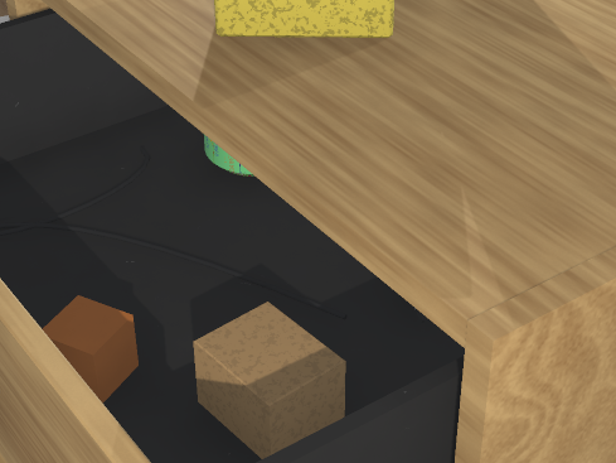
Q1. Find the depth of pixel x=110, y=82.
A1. 872 mm

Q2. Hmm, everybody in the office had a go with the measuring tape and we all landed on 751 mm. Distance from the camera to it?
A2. 751 mm

